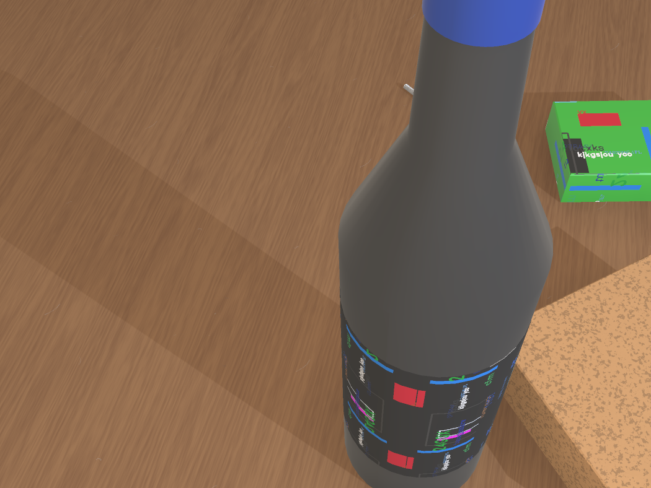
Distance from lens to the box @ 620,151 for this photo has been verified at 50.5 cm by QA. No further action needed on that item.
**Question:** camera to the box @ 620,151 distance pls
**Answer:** 50.5 cm

